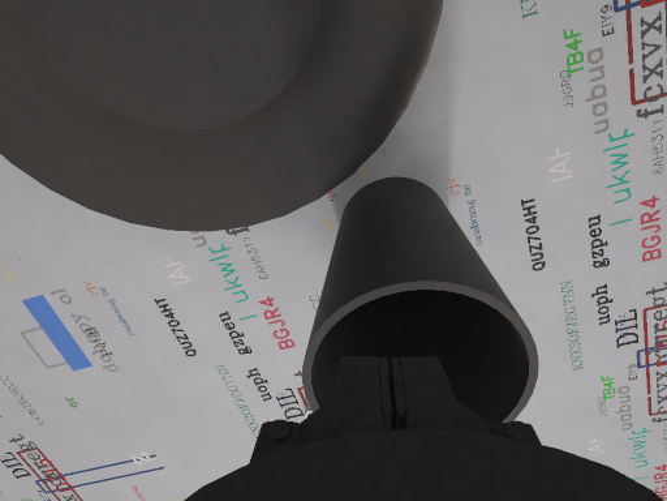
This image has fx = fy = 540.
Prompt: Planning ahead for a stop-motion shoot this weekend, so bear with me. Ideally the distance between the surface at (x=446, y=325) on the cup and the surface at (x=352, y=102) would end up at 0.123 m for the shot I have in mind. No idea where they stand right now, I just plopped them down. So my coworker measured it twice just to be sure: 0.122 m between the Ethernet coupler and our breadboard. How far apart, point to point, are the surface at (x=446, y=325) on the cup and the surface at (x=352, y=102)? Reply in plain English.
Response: 0.103 m or so.

